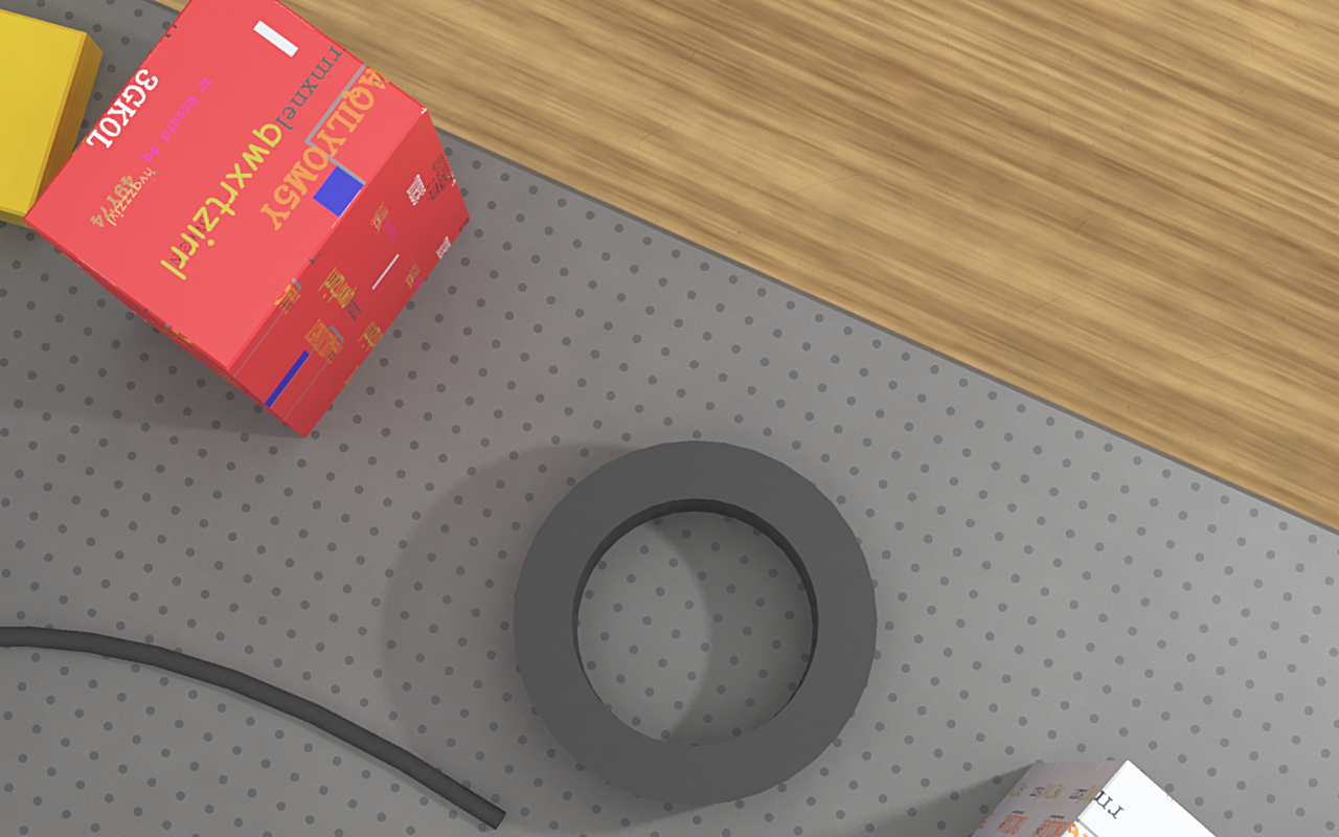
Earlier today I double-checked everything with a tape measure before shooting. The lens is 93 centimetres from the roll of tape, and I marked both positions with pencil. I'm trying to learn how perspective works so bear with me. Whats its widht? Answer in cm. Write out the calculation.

Distance from the camera = 93.0 cm (given)
Edges: (567, 494), (823, 750)
Size in pixels = sqrt((823 - 567)^2 + (750 - 494)^2) = 362 px
Focal length: about 3070 px
Actual size = distance from the camera * size in pixels / focal length = 93.0 * 362 / 3070 = 11.0 cm
